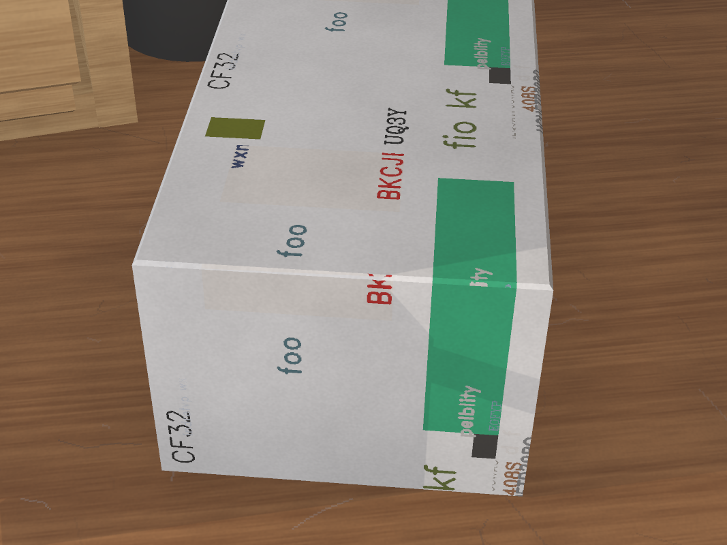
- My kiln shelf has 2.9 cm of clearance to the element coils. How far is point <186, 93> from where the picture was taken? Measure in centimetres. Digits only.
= 39.8
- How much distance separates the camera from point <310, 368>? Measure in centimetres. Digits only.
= 24.6
